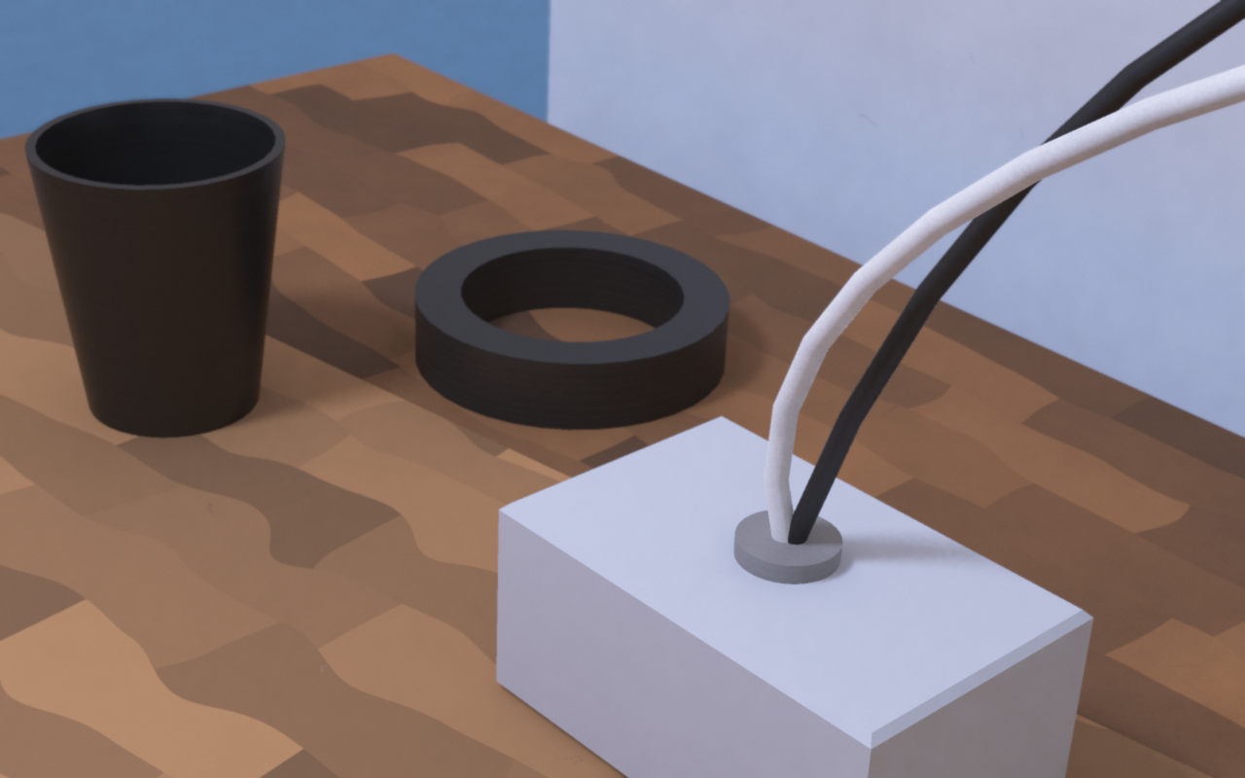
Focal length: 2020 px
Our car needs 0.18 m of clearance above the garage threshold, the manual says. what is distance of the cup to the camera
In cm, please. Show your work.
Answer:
Actual size ≈ 6.5 cm
Opposite edges: (54, 267), (271, 267)
Apparent size = 271 − 54 = 217 px
Distance = focal length × actual size / apparent size = 2020 × 6.5 / 217 = 60.5 cm
